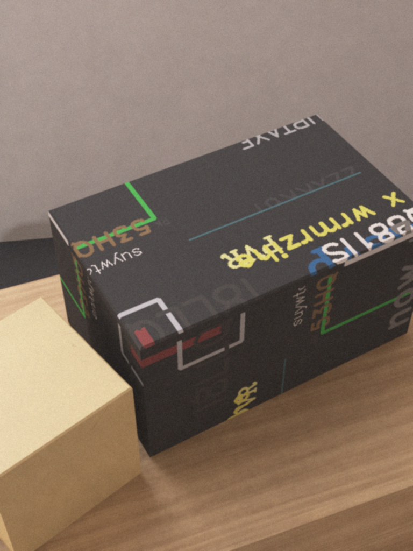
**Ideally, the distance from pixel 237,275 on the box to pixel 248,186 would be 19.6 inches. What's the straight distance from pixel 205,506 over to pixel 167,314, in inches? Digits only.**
3.1

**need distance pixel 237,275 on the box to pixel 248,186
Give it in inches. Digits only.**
1.9

